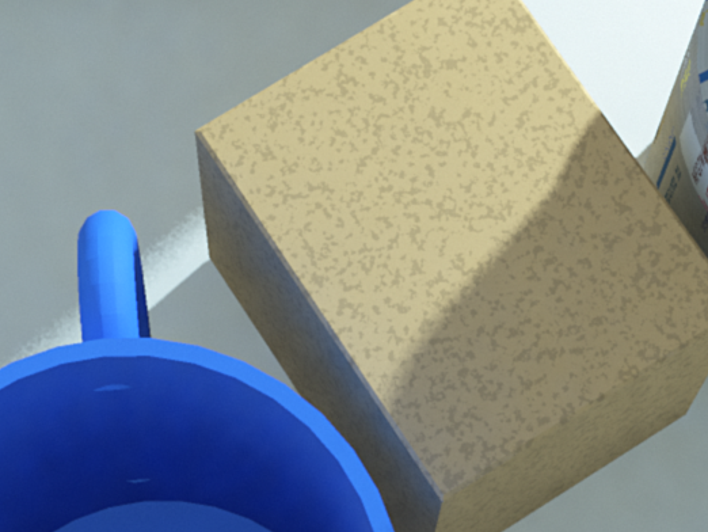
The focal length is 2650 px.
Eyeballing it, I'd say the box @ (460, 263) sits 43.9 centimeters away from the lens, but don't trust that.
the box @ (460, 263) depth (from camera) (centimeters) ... 47.5
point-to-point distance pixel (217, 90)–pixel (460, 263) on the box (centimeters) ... 11
